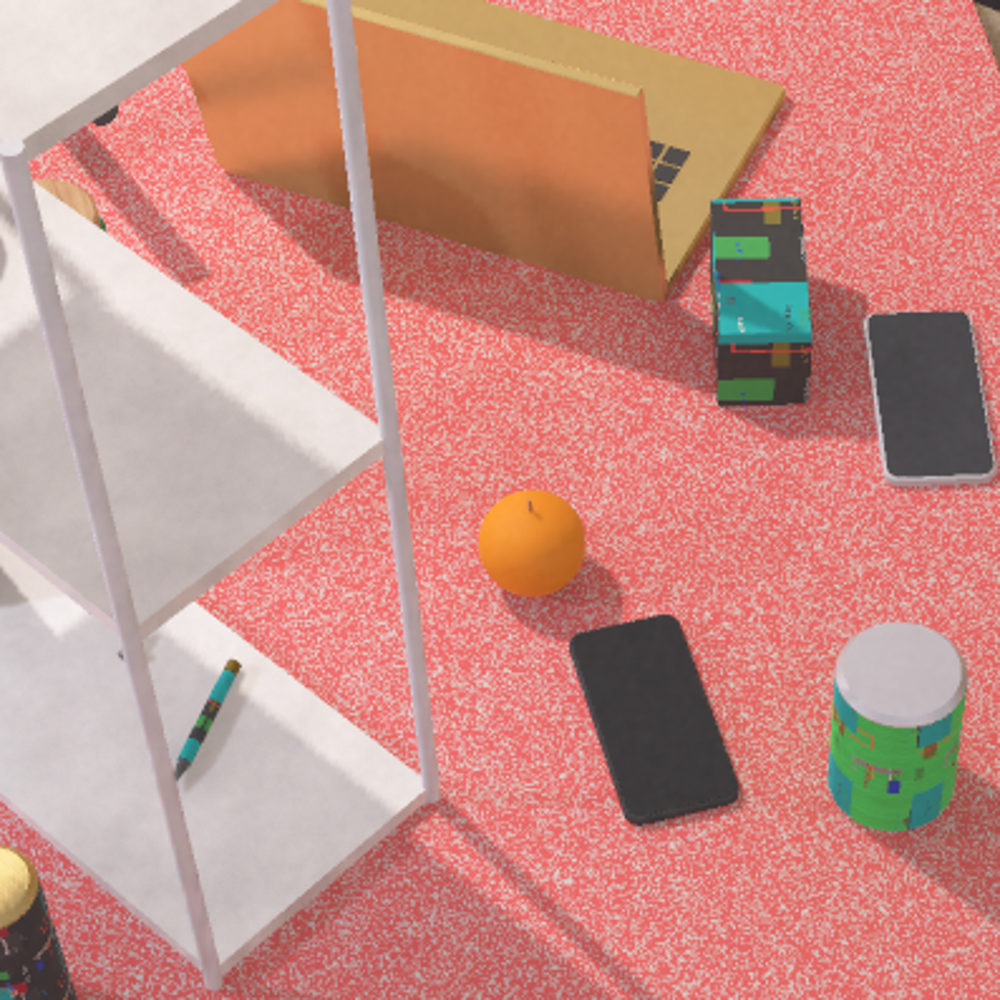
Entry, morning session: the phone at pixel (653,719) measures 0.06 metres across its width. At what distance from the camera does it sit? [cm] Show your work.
Actual size ~ 6.0 cm, as given
Endpoints: (598, 737), (706, 701)
Size in pixels = sqrt((706 - 598)**2 + (737 - 701)**2) = 114 px
Focal length ~ 2830 px
Depth = focal length * actual size / size in pixels = 2830 * 6.0 / 114 = 148.9 cm
